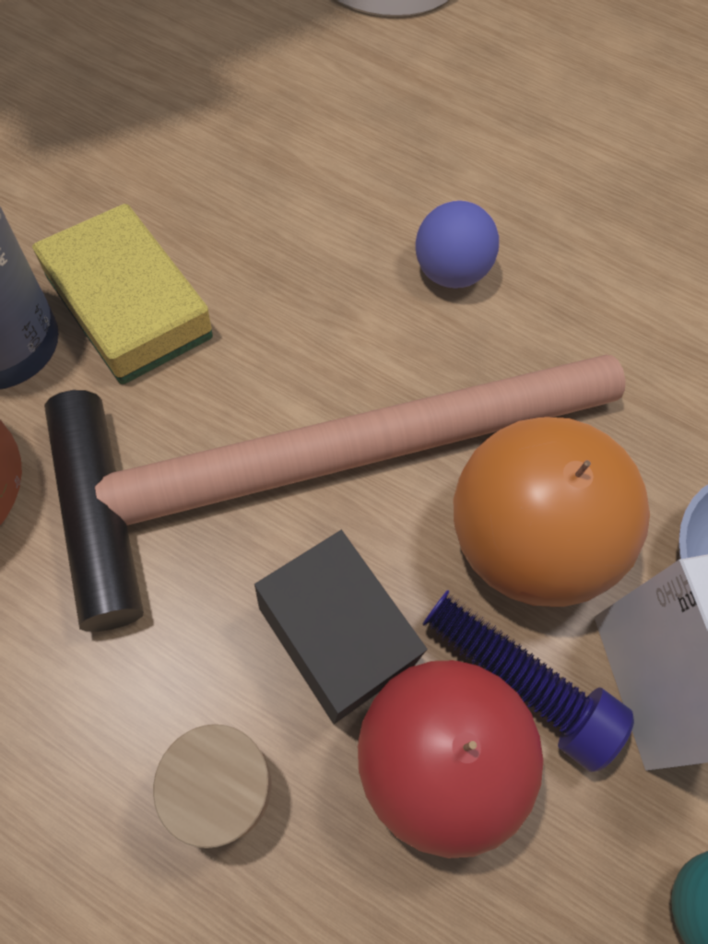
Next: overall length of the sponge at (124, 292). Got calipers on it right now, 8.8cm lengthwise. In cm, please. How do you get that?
Real size = 8.8 cm (from the question)
Answer: 8.8 cm
